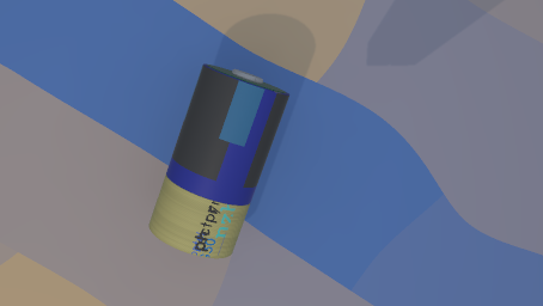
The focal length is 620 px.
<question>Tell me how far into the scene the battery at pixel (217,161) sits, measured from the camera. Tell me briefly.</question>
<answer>Close to 16.5 centimeters.</answer>
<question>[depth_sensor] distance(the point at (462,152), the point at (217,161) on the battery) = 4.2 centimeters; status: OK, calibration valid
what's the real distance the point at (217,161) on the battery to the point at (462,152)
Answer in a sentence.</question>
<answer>The answer is 4.2 centimeters.</answer>
